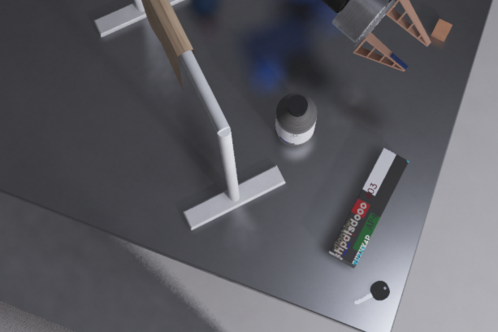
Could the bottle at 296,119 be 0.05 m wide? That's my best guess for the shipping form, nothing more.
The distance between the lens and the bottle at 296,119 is 1.26 m.
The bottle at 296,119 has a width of 0.06 m.
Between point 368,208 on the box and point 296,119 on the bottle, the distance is 0.18 m.
